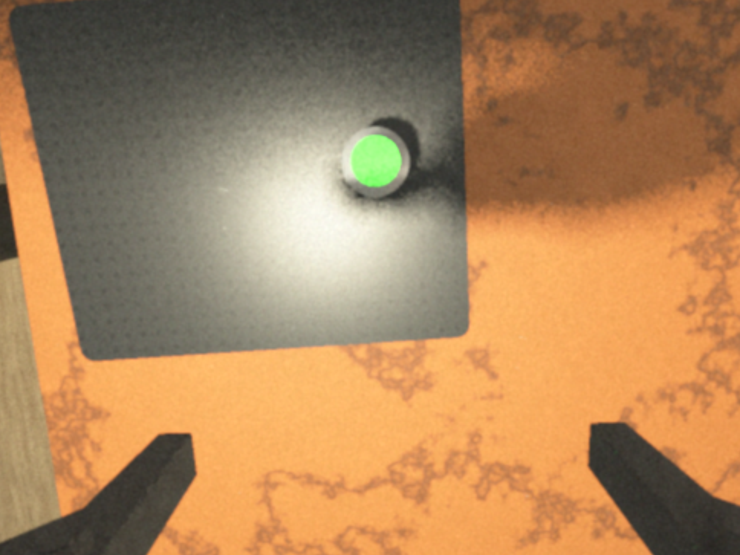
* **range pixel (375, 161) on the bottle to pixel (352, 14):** 15.6 centimetres.
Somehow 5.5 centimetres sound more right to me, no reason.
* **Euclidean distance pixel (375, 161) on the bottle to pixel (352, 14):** 15.6 centimetres.
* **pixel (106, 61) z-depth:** 38.2 centimetres.
